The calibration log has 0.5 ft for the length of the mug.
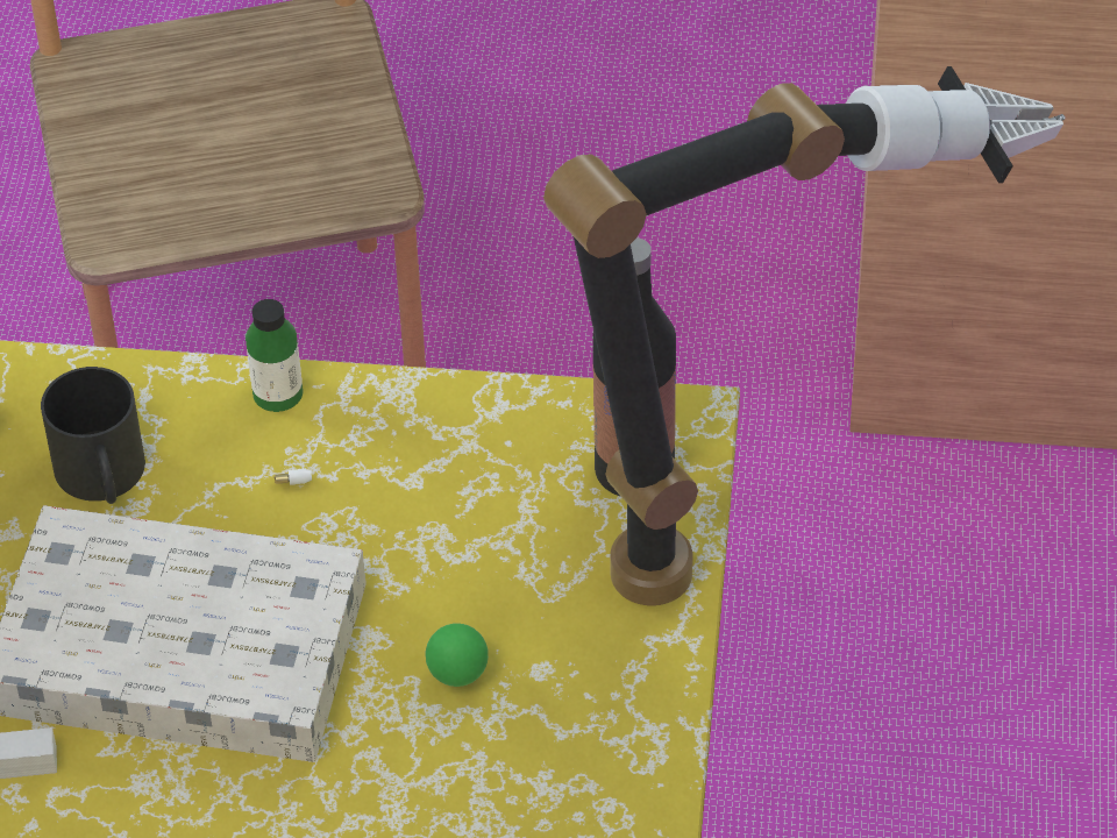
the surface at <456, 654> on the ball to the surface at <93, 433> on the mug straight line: 1.9 ft
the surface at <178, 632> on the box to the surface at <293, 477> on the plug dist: 0.9 ft
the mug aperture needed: 0.3 ft
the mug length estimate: 0.5 ft
